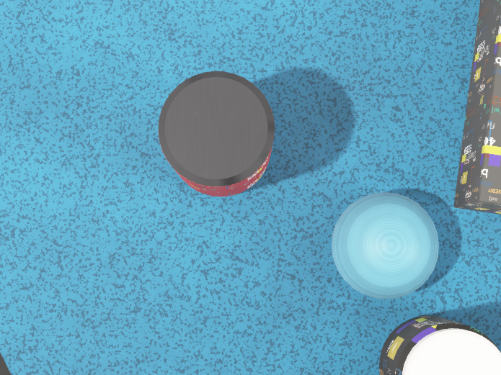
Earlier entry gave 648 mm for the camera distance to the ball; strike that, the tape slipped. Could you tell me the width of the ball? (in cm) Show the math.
Depth ≈ 74.1 cm
Edges: (347, 208), (422, 283)
Span in the image = √((422 - 347)² + (283 - 208)²) = 106 px
Focal length ≈ 1200 px
True span = depth × span in the image / focal length = 74.1 × 106 / 1200 = 6.5 cm
